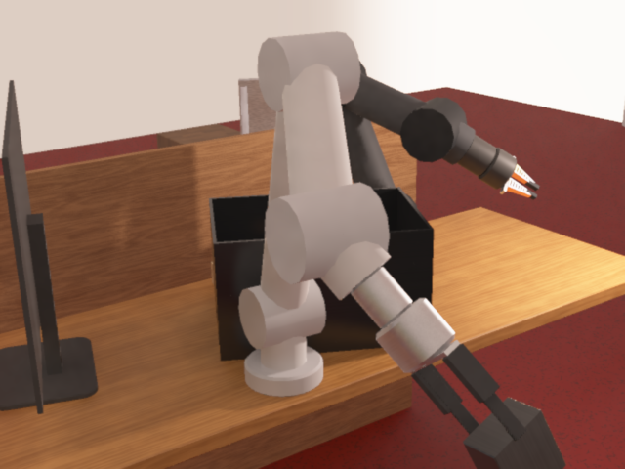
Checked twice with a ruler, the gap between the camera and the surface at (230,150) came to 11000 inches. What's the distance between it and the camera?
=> I think there's been a mix-up: it looks like 86.5 inches, not 11000 inches.
